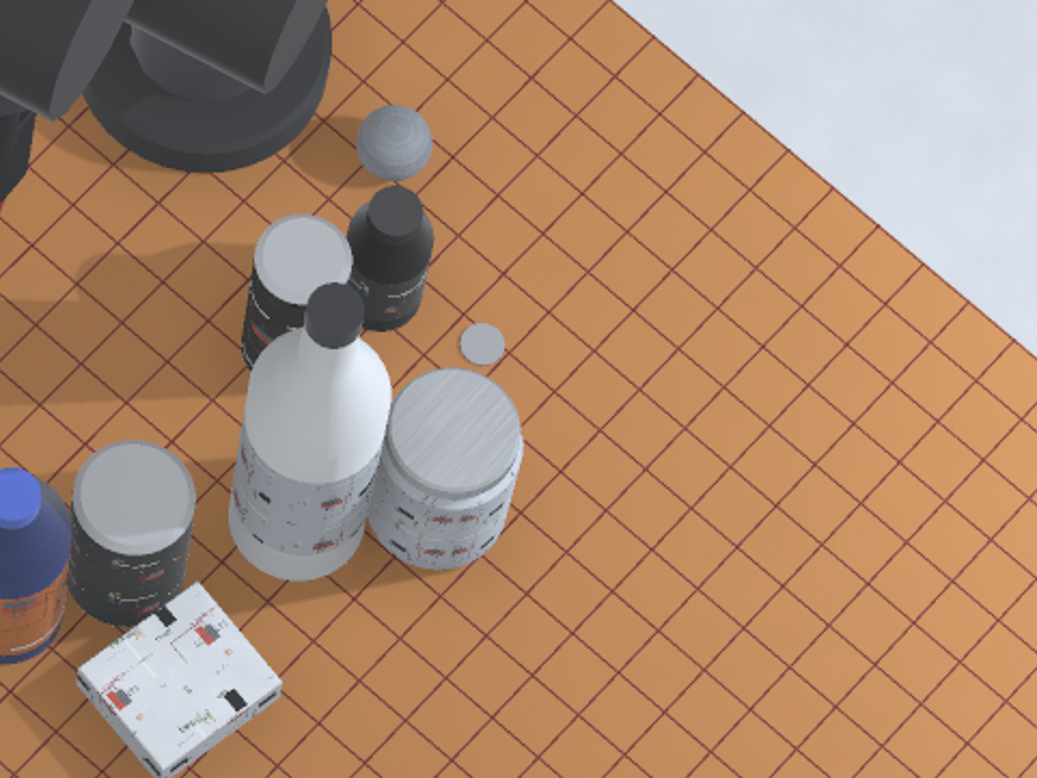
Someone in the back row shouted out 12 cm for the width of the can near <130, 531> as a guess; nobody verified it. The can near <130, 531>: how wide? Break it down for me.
Distance from the camera ≈ 372.8 cm
Endpoints: (72, 525), (187, 541)
Size in the image = √((187 − 72)² + (541 − 525)²) = 116 px
Focal length ≈ 6970 px
Physical size = distance from the camera × size in the image ÷ focal length = 372.8 × 116 ÷ 6970 = 6.2 cm
